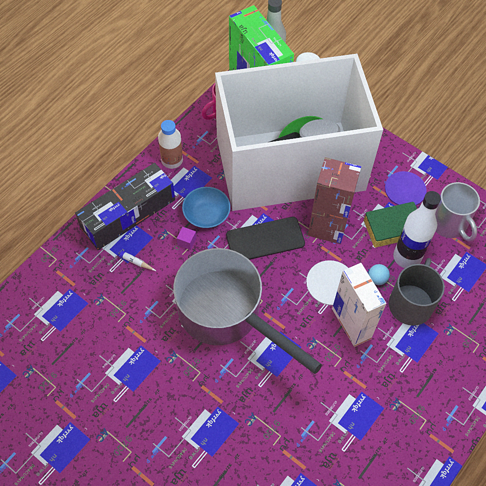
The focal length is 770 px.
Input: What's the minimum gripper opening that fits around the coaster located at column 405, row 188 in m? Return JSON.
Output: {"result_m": 0.09}
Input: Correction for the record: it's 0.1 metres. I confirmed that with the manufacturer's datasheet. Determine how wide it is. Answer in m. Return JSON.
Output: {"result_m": 0.1}
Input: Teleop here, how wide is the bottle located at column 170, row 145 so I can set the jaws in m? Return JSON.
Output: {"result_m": 0.05}
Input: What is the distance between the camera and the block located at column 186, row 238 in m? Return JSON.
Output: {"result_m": 1.77}
